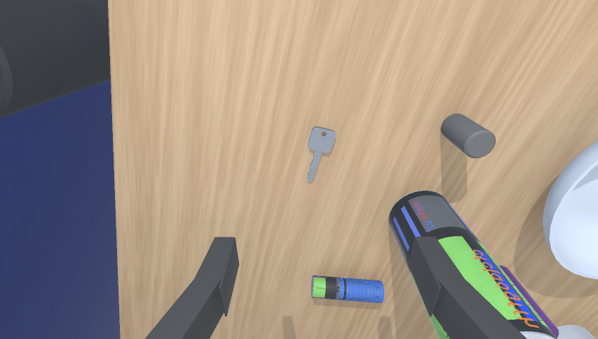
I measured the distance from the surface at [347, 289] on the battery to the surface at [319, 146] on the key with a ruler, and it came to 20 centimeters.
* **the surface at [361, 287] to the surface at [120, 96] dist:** 35.9 centimeters
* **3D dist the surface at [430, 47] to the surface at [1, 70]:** 38 centimeters
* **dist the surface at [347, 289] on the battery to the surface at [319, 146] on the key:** 20 centimeters
